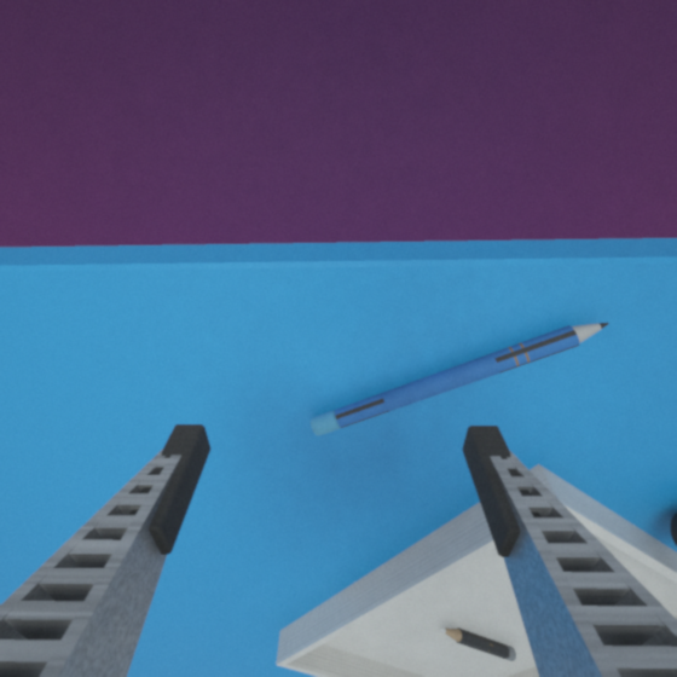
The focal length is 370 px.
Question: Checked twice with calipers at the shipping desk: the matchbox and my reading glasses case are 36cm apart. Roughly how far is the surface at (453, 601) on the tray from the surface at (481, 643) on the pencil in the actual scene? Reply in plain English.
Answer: Straight-line distance, the surface at (453, 601) on the tray to the surface at (481, 643) on the pencil: 6.9cm.

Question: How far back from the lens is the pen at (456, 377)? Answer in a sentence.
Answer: Seen from the camera, the pen at (456, 377) lies at a depth of 17.4cm.

